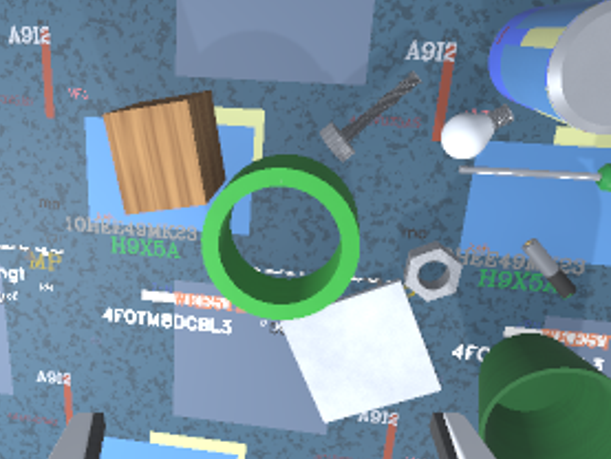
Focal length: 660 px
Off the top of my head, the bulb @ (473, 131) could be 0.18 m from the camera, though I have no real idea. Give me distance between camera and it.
I'd estimate 0.41 m.
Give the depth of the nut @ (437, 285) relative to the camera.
Maybe 0.45 m.
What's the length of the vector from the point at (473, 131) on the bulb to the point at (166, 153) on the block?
approx 0.18 m
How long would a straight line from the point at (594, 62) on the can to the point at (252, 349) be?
They're about 0.29 m apart.
